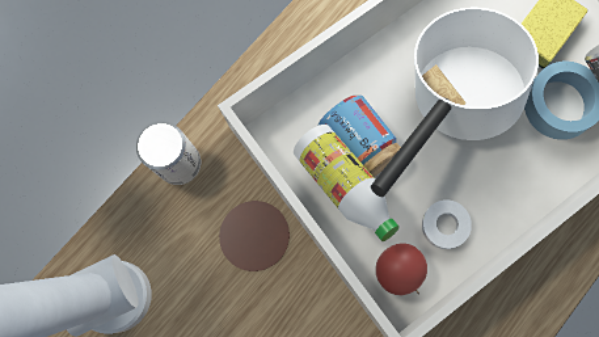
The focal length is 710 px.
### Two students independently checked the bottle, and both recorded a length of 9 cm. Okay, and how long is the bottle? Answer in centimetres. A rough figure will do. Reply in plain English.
It's 9 cm, as stated.

